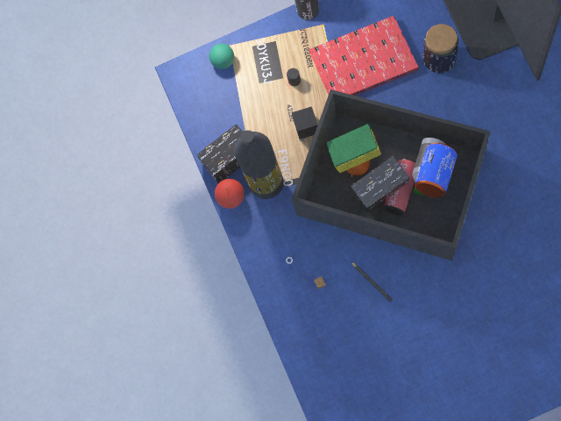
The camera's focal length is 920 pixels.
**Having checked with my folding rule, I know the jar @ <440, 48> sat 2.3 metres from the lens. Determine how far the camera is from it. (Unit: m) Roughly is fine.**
2.3 metres

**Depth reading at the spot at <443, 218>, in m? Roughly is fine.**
approx. 2.3 metres

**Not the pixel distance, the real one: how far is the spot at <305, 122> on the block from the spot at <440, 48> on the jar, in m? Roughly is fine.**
approx. 0.4 metres

